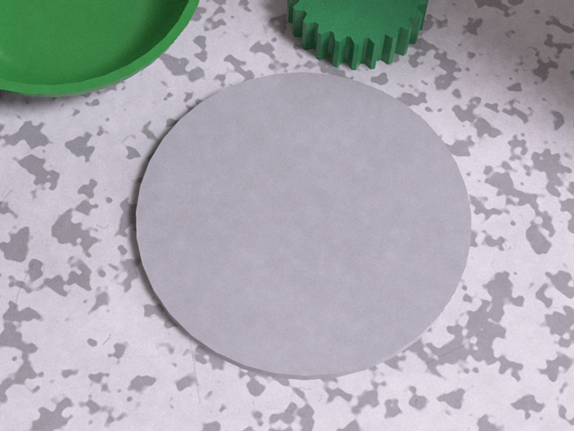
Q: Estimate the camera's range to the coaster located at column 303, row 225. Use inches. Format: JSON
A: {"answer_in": 10.8}
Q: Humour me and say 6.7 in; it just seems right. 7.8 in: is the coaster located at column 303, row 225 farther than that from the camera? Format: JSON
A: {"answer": true}
